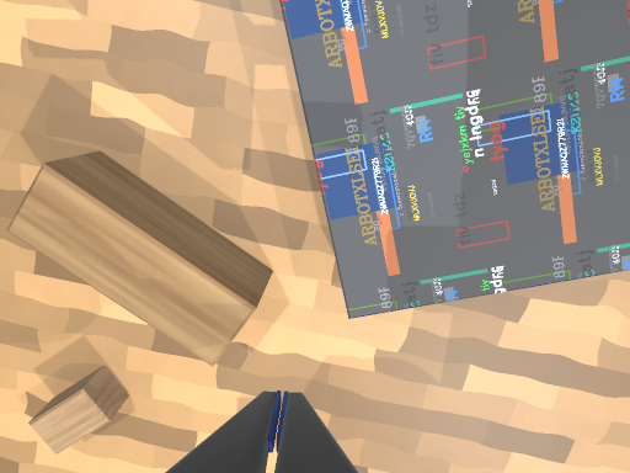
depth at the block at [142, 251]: 8 inches
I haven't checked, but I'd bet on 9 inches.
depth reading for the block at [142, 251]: 8 inches
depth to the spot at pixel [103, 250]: 8 inches
